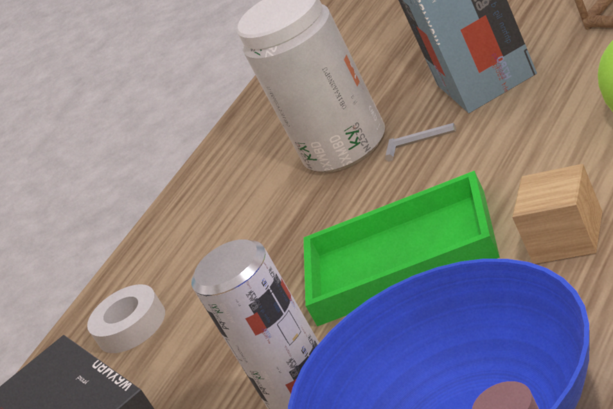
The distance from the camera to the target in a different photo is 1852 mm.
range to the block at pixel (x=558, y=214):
952 mm.
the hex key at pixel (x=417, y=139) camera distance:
1188 mm.
